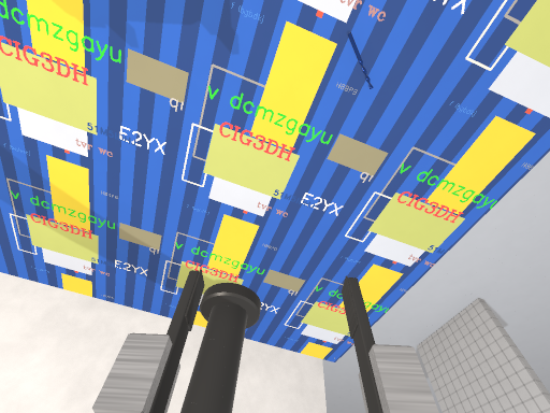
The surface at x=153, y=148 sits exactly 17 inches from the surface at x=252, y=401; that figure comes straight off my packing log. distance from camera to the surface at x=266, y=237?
13 inches
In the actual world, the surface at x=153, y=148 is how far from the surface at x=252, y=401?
17 inches
